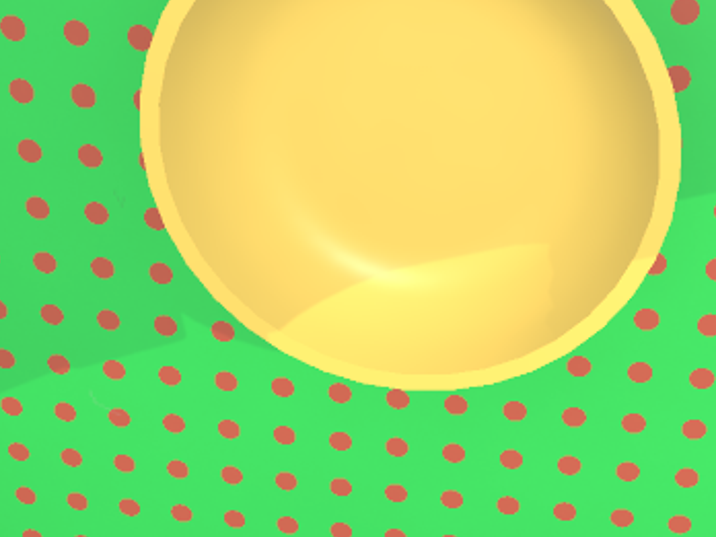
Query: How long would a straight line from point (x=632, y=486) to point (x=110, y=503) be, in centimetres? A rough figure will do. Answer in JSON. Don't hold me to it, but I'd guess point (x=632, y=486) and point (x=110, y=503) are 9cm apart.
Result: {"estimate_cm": 10}
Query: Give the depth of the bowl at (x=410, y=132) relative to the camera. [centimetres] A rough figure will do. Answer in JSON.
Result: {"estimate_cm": 20}
